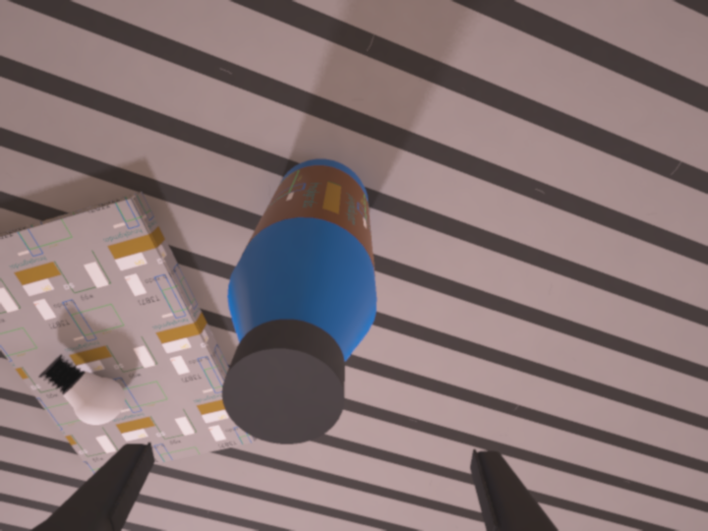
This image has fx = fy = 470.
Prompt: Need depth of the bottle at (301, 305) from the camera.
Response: 12.7 cm

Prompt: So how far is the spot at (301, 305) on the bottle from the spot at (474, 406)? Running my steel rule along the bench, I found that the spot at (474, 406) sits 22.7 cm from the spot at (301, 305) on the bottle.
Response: 22.7 cm

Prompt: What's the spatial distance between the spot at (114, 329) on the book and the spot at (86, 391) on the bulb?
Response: 3.8 cm

